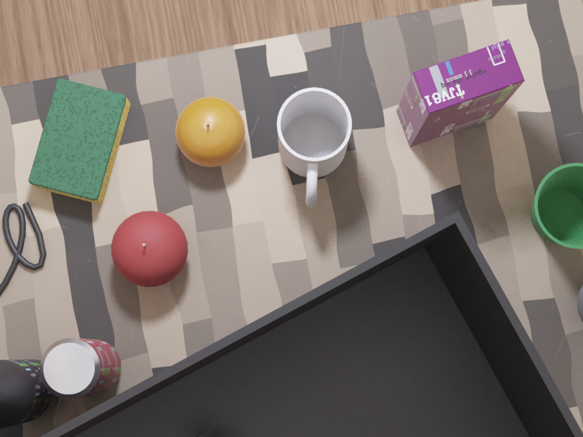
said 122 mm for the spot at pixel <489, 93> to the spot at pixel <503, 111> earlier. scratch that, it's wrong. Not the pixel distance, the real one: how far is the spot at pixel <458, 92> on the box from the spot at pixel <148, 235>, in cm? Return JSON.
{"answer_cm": 31.9}
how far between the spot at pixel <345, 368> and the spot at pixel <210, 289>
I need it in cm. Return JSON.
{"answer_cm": 15.5}
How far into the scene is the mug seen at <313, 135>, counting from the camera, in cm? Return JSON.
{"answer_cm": 115.4}
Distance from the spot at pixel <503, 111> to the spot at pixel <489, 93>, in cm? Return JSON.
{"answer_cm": 16.4}
